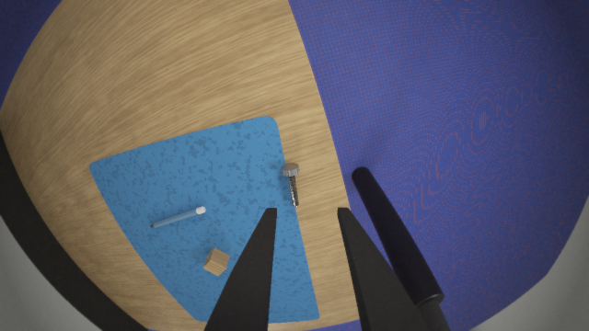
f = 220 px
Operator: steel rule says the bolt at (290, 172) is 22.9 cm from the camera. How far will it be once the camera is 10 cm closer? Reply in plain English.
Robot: That comes to 12.9 cm.
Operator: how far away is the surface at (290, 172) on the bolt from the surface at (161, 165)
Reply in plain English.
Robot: Between the surface at (290, 172) on the bolt and the surface at (161, 165), the distance is 16 cm.
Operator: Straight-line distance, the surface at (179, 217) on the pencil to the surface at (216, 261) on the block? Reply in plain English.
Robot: Measured point to point, the surface at (179, 217) on the pencil and the surface at (216, 261) on the block are 8.1 cm apart.
